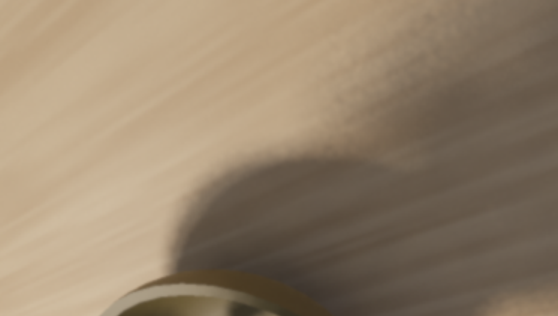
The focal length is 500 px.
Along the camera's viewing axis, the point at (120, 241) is 14 centimeters out.
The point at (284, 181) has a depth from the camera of 12 centimeters.
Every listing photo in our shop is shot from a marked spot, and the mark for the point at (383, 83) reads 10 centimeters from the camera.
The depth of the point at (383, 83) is 10 centimeters.
